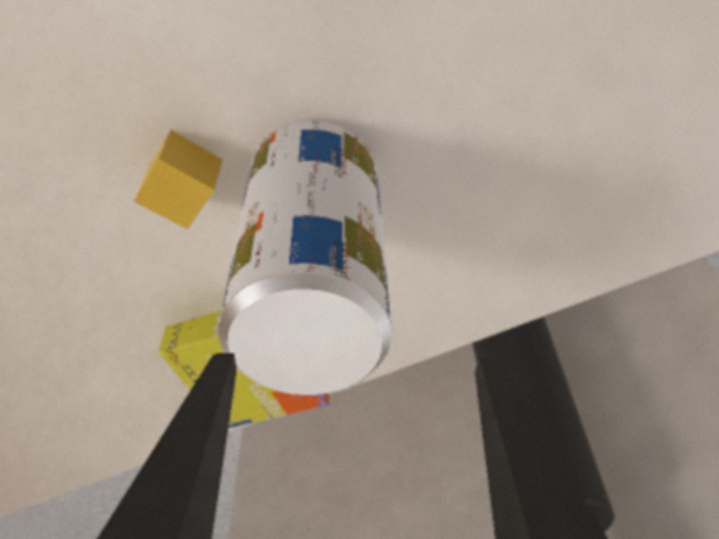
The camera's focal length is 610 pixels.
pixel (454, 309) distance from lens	38.7 cm
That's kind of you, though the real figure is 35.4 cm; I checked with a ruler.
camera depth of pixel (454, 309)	35.4 cm
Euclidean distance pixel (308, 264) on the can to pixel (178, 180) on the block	9.9 cm
